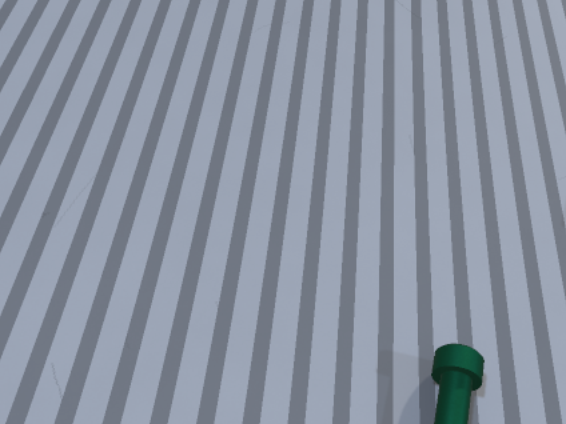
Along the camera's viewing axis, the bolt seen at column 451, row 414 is 21.3 cm out.
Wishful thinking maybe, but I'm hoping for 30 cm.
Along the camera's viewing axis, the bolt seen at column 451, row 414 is 21.3 cm out.
